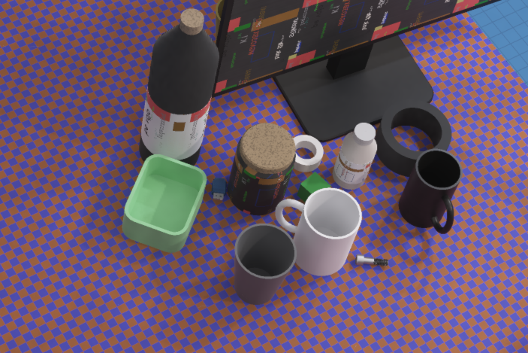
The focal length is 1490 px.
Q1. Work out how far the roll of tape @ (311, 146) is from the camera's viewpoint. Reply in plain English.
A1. Approximately 2.17 m.

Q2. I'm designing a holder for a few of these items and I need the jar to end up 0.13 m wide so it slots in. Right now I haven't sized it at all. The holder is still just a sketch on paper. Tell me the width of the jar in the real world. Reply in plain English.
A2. Something like 0.08 m.

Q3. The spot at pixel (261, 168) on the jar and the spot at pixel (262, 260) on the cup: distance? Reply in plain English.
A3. Roughly 0.13 m.

